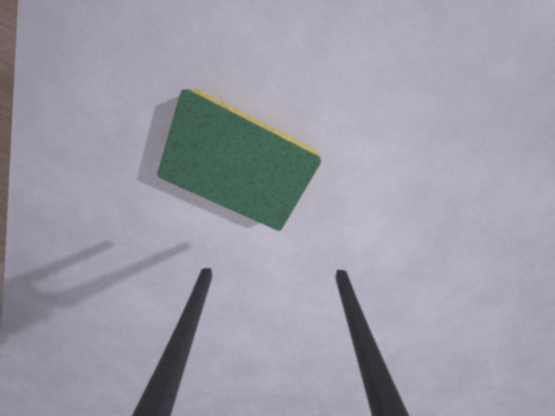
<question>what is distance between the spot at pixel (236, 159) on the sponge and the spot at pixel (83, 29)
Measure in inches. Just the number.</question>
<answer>5.3</answer>
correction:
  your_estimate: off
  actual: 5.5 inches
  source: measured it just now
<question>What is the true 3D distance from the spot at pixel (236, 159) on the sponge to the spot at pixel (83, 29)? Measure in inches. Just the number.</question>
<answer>5.5</answer>
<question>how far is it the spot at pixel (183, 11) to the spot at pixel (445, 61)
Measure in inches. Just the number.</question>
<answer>7.2</answer>
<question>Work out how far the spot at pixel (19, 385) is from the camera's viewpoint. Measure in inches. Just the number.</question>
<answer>15.4</answer>
